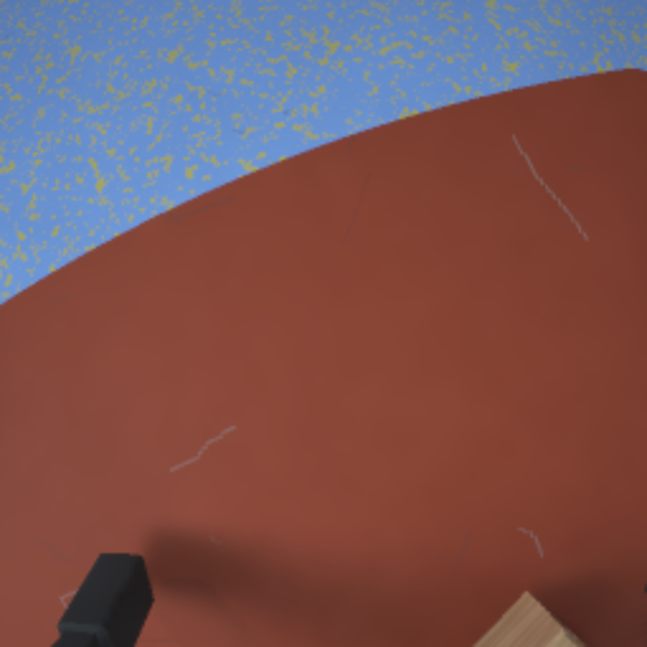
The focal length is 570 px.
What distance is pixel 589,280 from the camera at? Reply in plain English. It's 12.4 centimetres away.
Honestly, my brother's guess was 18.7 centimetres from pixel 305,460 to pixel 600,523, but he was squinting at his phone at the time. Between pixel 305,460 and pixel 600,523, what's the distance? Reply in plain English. About 7.1 centimetres apart.
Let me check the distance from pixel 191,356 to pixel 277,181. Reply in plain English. Straight line: 4.3 centimetres.
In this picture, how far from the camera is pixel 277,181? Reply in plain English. I'd say 12.8 centimetres.
